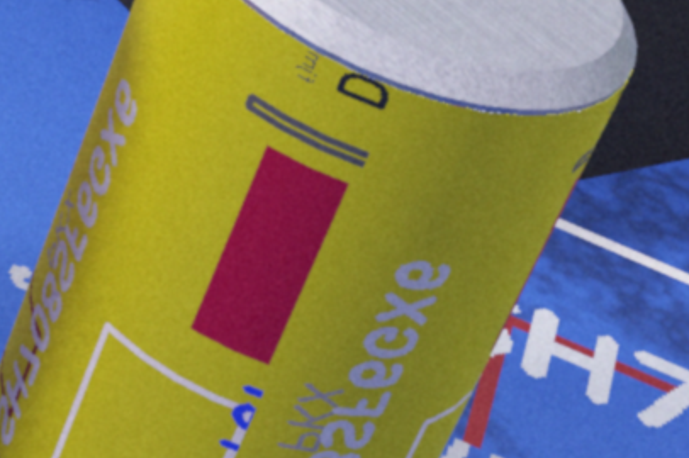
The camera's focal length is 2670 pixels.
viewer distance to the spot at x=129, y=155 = 40.1 centimetres
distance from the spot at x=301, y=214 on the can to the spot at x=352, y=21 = 3 centimetres
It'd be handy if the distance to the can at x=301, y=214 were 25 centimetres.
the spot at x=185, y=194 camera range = 39.3 centimetres
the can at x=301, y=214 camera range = 38.6 centimetres
